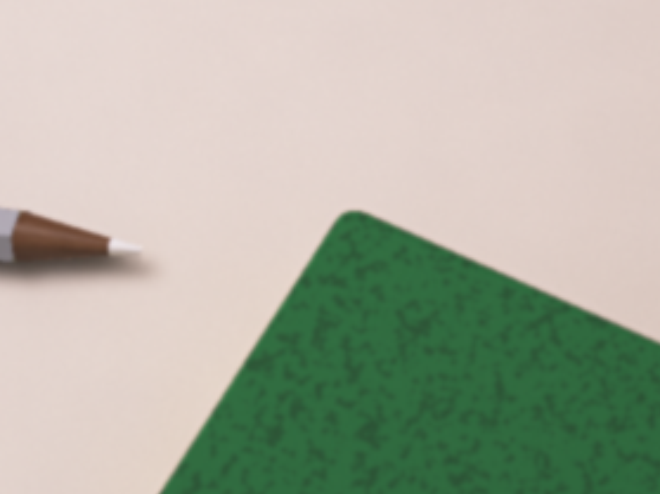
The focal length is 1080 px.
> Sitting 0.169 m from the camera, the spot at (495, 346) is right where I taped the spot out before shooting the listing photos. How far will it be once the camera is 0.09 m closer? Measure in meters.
0.079 m
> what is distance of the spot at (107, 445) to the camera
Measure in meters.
about 0.203 m
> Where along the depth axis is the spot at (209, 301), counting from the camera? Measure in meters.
about 0.216 m
